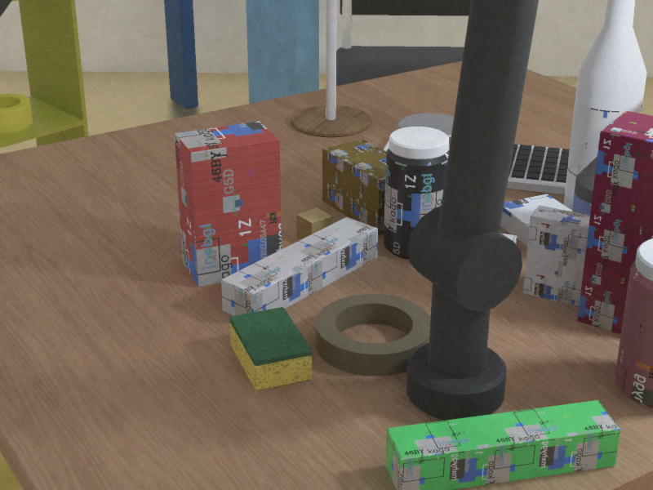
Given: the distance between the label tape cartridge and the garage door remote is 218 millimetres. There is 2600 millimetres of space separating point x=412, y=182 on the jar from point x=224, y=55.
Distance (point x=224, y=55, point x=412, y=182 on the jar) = 2600 millimetres
